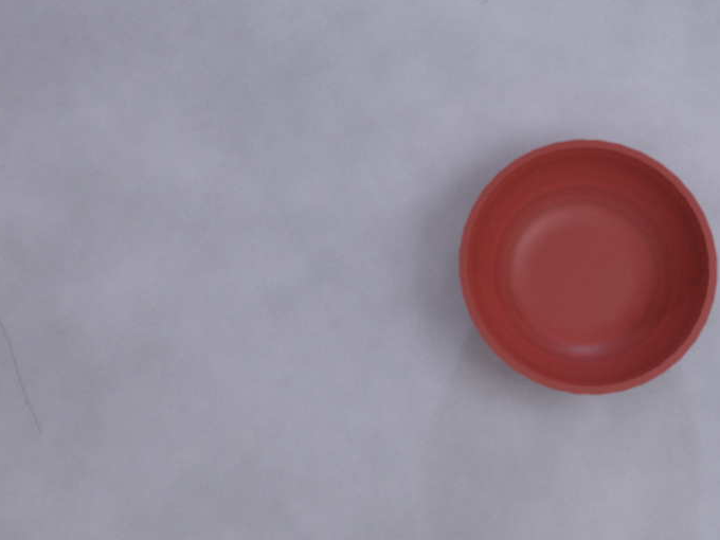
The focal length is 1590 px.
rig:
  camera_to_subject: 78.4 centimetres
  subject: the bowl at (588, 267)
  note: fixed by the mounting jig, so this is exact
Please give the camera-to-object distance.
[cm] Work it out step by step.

Depth = 78.4 cm (given)
Answer: 78.4 cm
